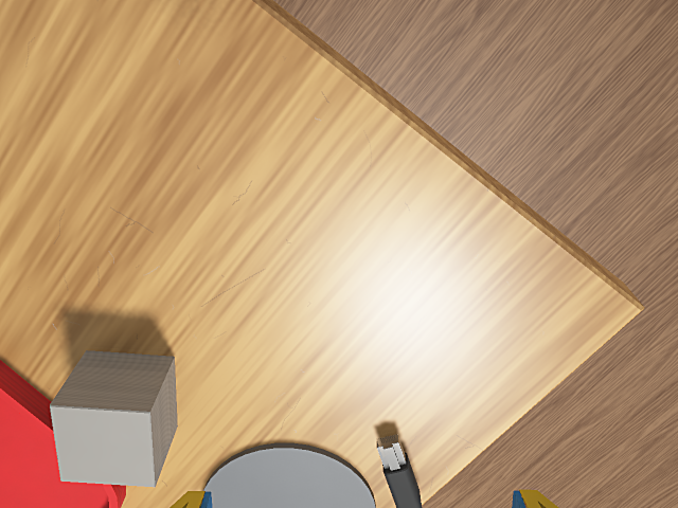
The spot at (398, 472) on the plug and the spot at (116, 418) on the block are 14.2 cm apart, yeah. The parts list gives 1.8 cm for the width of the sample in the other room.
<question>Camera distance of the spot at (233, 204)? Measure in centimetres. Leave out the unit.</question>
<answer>28.2</answer>
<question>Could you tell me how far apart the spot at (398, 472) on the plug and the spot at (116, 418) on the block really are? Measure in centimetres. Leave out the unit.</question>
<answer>14.2</answer>
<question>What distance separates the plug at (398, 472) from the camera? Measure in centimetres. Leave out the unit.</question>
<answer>32.7</answer>
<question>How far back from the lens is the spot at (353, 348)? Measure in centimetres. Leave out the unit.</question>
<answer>31.2</answer>
